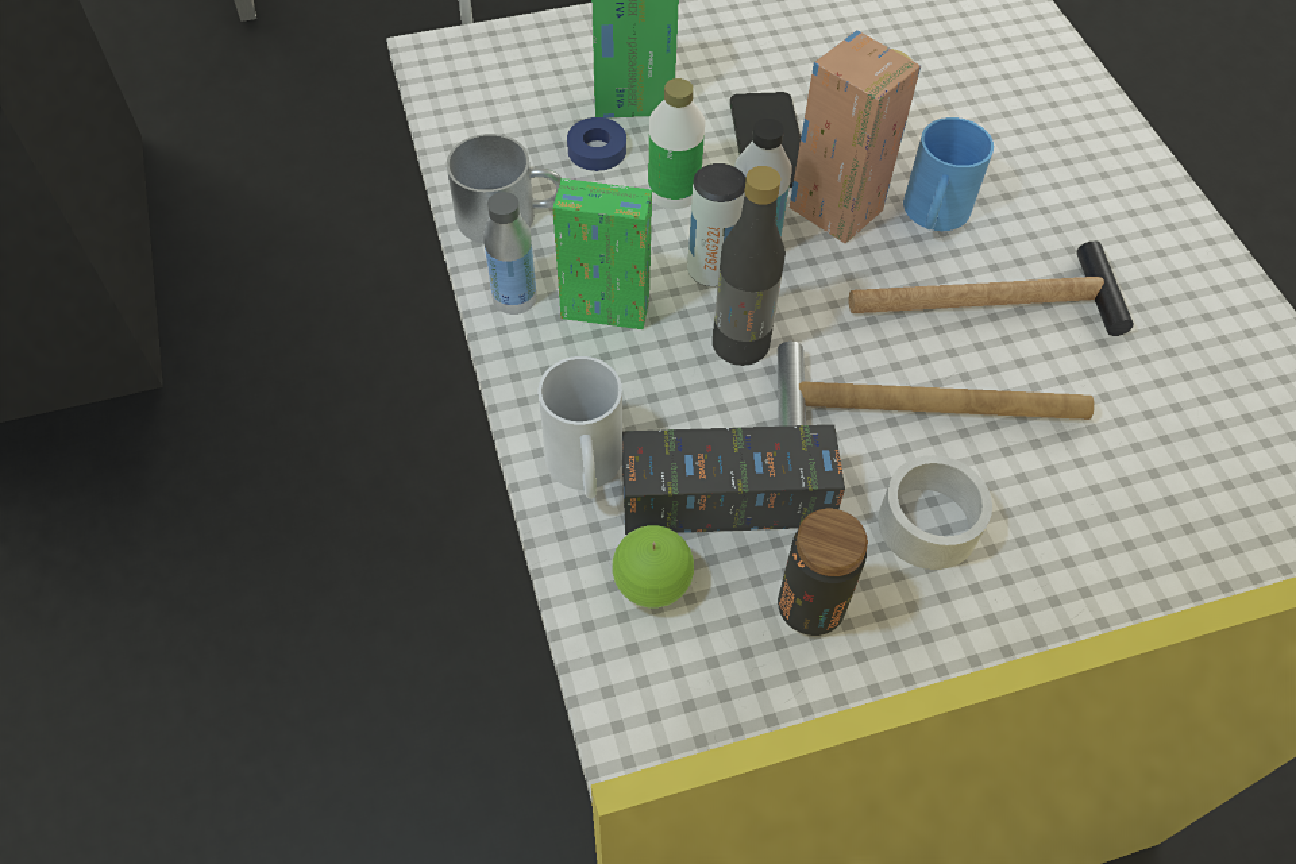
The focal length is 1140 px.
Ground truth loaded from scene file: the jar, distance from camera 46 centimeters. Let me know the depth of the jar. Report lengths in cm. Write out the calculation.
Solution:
Distance from the camera: about 46.0 cm (from the question)
Answer: 46.0 cm
